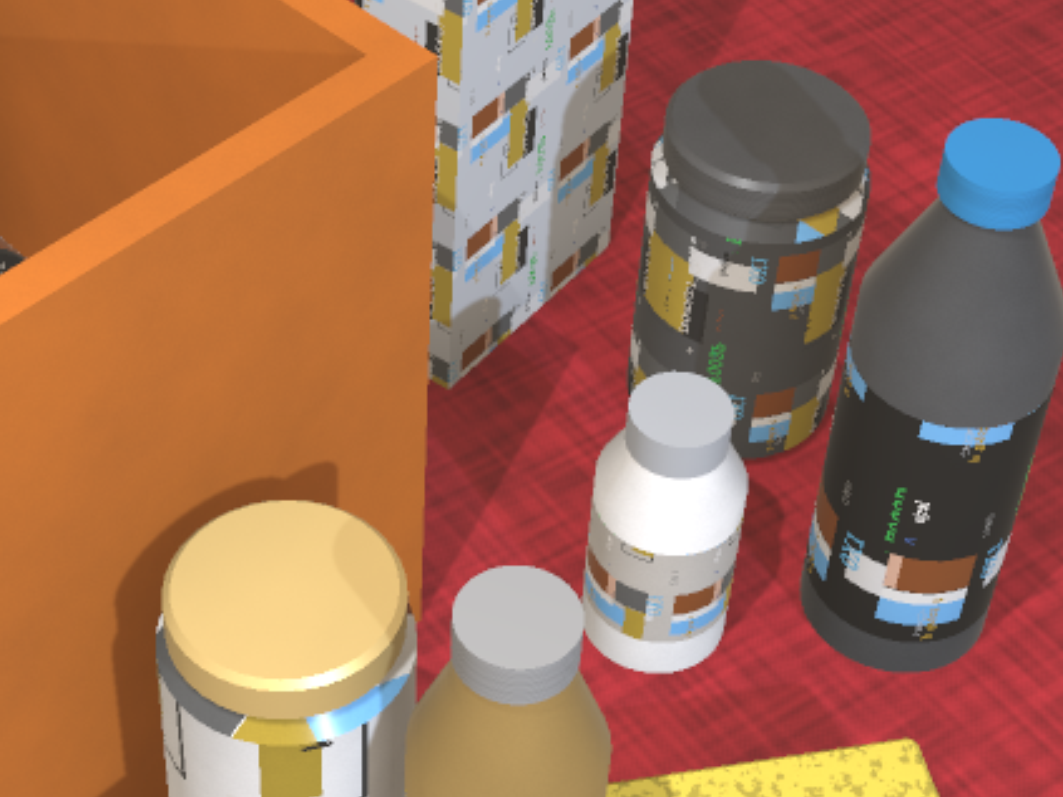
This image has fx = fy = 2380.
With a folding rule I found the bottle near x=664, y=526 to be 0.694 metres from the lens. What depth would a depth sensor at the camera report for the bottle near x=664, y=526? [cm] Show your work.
Depth ≈ 69.4 cm (from the question)
Answer: 69.4 cm
